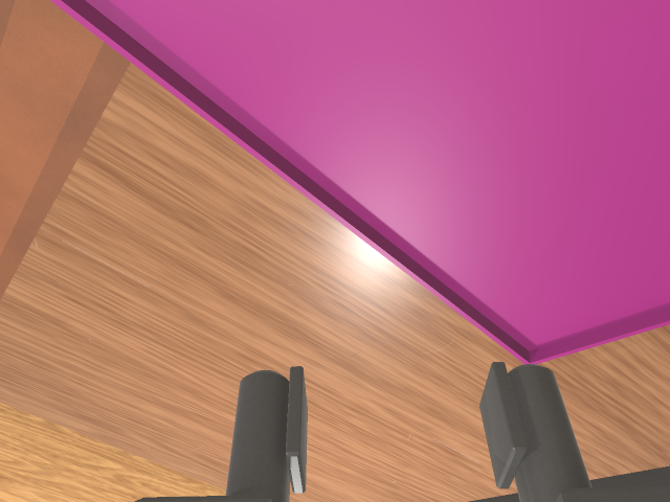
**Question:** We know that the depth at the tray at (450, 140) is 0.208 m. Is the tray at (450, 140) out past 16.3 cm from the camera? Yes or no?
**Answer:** Yes

